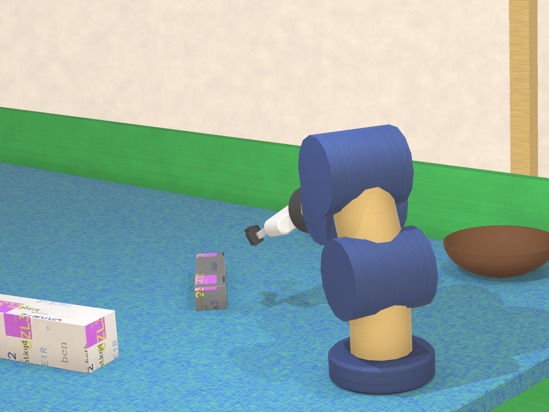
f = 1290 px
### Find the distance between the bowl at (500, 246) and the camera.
About 2.09 m.

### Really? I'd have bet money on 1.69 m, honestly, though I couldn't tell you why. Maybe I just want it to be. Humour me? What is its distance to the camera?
About 2.09 m.

